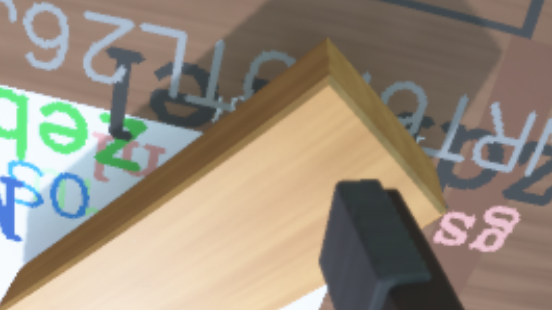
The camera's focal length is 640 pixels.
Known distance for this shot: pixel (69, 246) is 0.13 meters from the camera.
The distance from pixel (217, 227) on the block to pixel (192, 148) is 0.017 meters.
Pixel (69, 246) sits 0.13 meters from the camera.
